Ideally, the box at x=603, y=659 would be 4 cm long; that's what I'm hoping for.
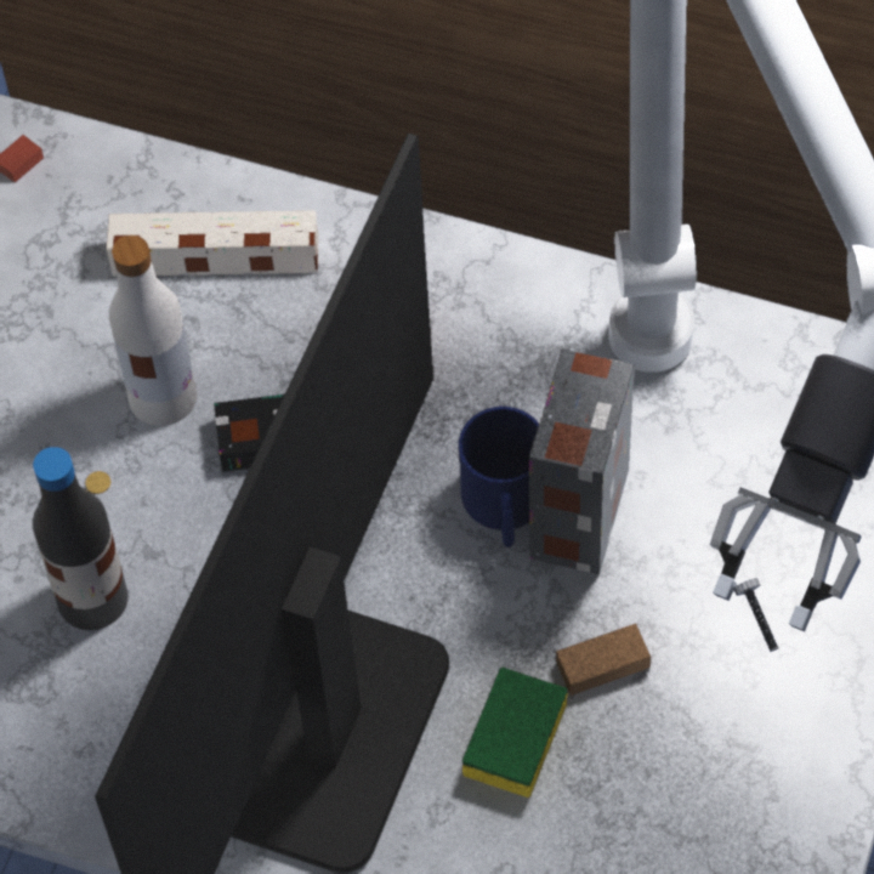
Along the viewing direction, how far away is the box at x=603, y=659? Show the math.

Physical size ≈ 7.4 cm
Opposite edges: (561, 674), (645, 644)
Size in the image = √((645 - 561)² + (674 - 644)²) = 89 px
Focal length ≈ 2890 px
Depth = focal length · physical size / size in the image = 2890 · 7.4 / 89 = 240.3 cm
